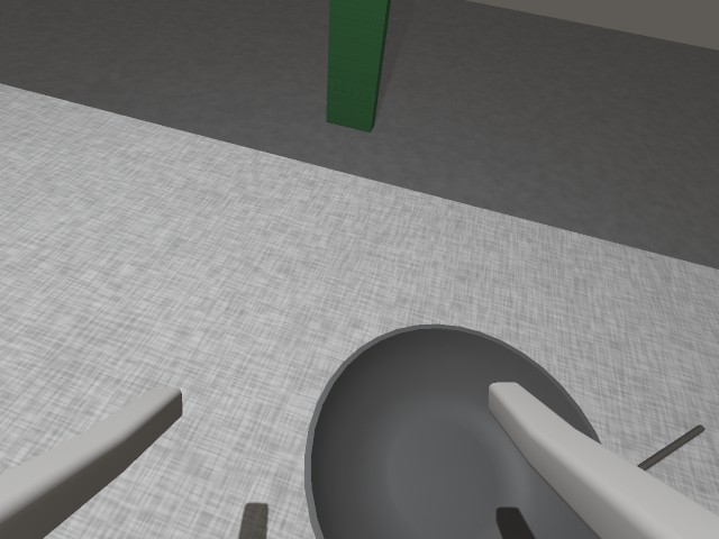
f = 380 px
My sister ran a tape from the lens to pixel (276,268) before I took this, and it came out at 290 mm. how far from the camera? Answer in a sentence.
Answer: In camera coordinates, pixel (276,268) has a depth of 290 mm.
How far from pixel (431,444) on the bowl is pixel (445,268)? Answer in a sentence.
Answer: Going straight from pixel (431,444) on the bowl to pixel (445,268) covers 138 mm.
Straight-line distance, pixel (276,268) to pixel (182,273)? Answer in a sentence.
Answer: A straight line from pixel (276,268) to pixel (182,273) would be 68 mm long.
